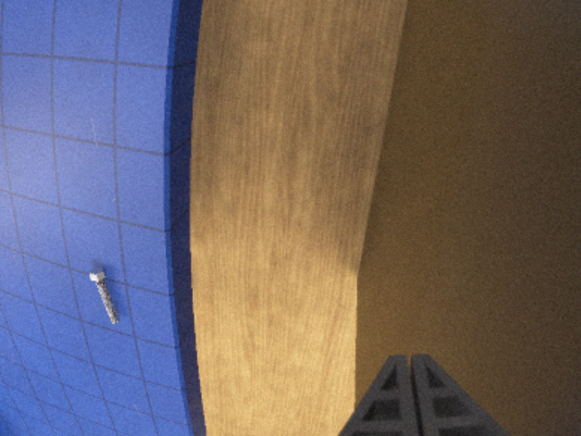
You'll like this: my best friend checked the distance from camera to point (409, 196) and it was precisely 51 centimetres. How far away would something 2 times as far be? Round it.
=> 102 centimetres
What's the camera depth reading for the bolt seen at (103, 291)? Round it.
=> 21 centimetres
